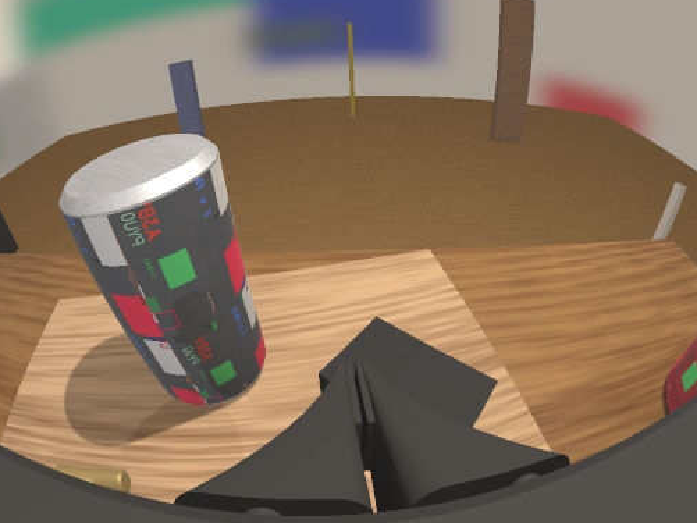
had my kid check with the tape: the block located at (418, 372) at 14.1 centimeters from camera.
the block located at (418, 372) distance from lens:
14.1 centimeters.
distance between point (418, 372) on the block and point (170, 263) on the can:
10.8 centimeters.
